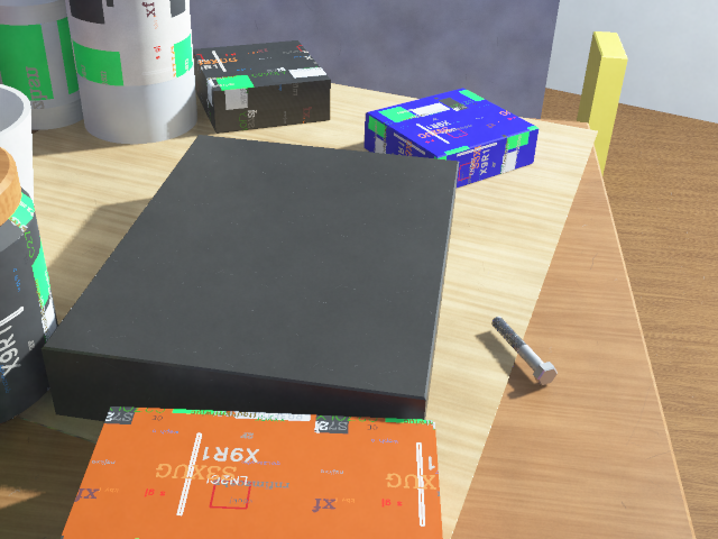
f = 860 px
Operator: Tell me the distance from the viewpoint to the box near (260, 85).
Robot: 573 mm
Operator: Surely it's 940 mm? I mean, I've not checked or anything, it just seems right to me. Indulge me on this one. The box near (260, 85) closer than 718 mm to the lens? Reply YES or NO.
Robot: YES
